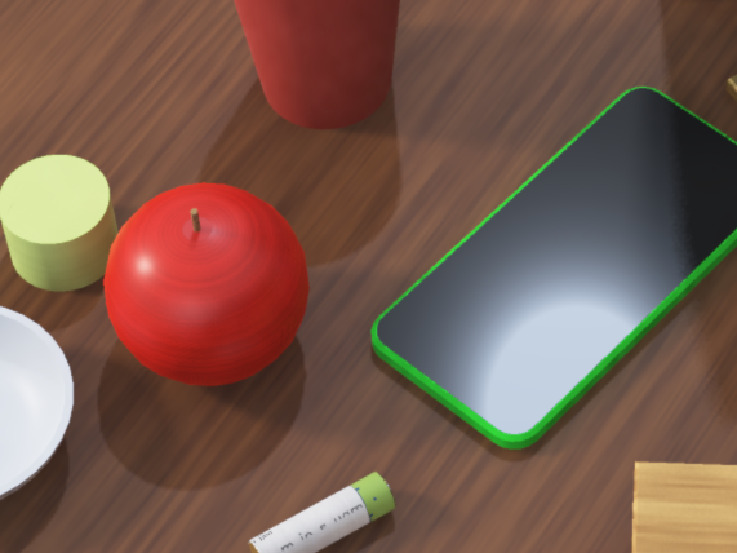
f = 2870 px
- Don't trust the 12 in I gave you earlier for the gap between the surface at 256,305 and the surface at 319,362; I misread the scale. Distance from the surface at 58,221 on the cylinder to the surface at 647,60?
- 9.3 in
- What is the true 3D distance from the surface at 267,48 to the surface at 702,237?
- 6.8 in
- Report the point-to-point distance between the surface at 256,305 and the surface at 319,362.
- 2.2 in
